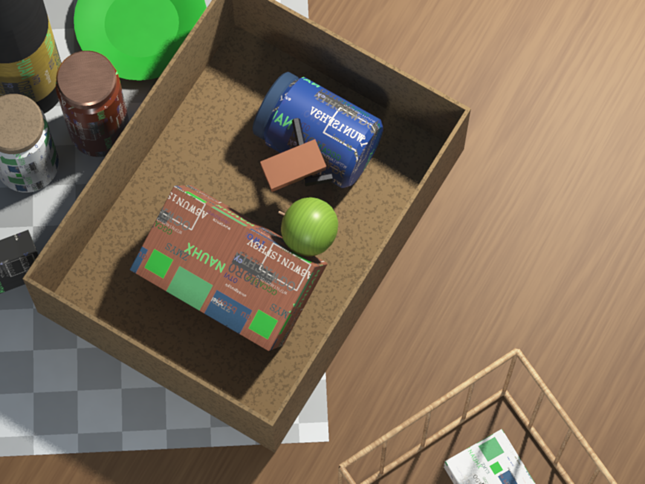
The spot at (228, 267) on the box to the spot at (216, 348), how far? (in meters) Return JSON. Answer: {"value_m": 0.11}
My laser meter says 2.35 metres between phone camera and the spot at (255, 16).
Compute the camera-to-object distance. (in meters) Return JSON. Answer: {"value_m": 2.35}
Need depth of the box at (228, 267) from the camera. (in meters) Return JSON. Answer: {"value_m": 2.23}
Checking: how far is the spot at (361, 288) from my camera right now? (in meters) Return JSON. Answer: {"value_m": 2.2}
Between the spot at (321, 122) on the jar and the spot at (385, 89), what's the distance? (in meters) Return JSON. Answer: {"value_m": 0.09}
